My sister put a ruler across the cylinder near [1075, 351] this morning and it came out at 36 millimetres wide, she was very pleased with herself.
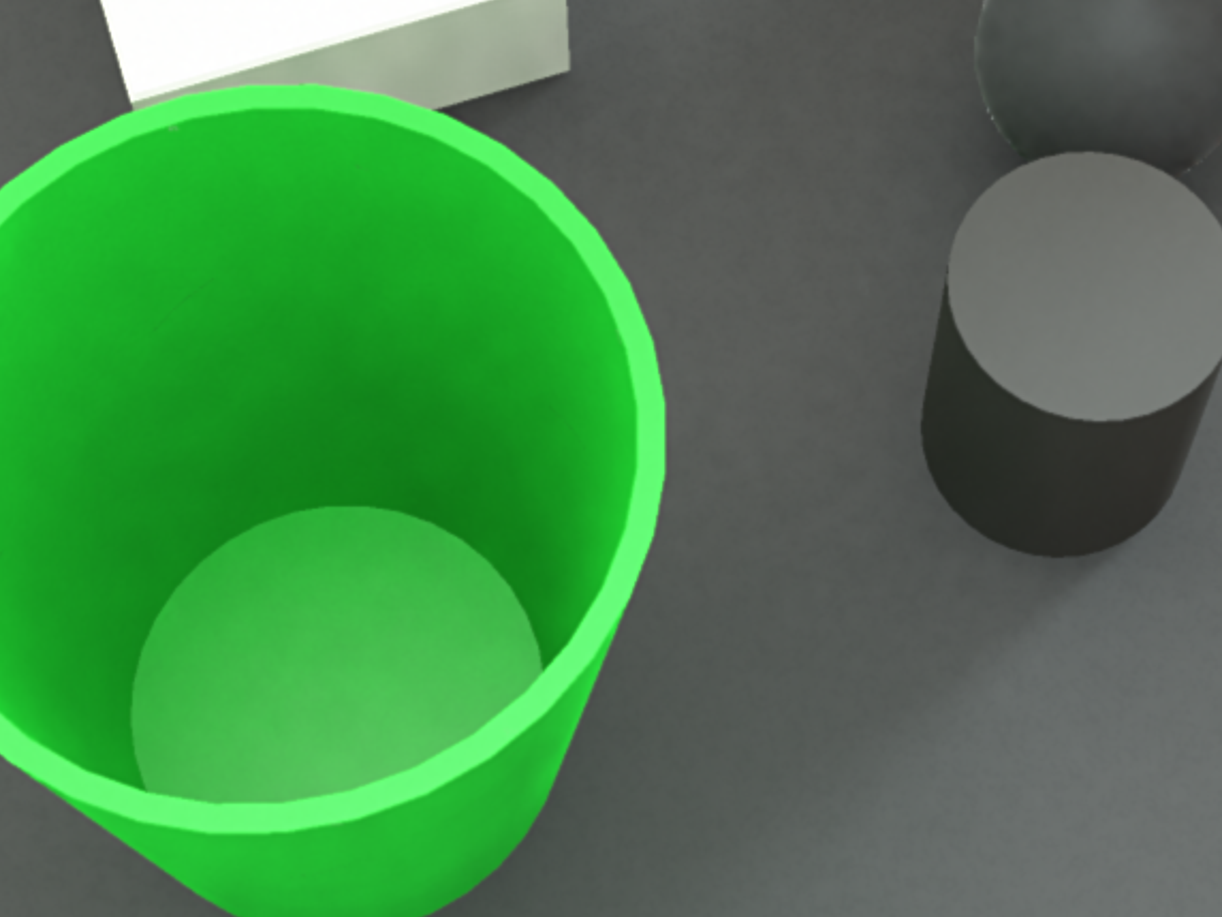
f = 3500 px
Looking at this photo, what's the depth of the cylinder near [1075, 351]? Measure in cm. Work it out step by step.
True size = 3.6 cm (given)
Endpoints: (940, 310), (1207, 399)
Apparent size = sqrt((1207 - 940)^2 + (399 - 310)^2) = 281 px
Depth = focal length * true size / apparent size = 3500 * 3.6 / 281 = 44.8 cm
